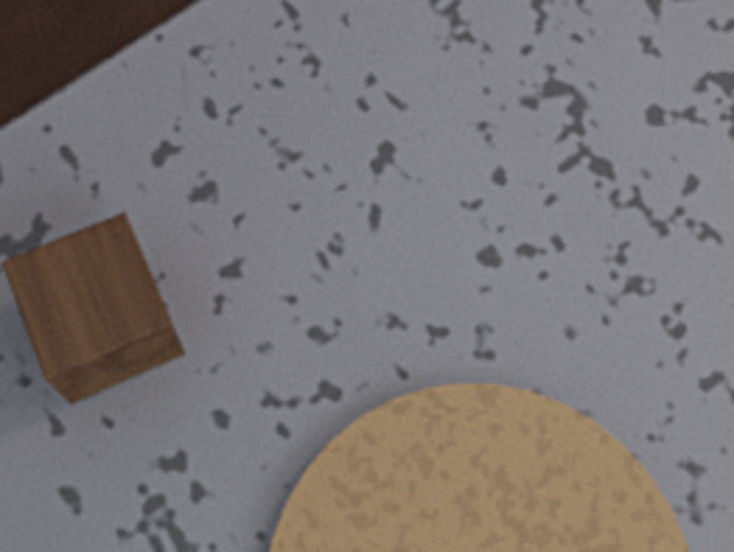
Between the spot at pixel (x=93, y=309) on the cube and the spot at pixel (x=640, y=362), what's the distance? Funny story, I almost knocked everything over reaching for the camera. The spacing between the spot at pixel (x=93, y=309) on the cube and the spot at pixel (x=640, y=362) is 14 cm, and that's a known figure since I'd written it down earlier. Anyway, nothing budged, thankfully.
14 cm
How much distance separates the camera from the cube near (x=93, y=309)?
24.9 cm
